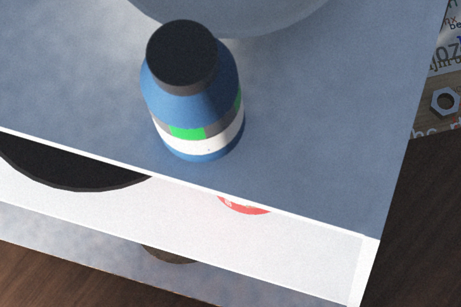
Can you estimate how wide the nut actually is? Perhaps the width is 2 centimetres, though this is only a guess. 3 centimetres
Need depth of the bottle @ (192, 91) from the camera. 46 centimetres
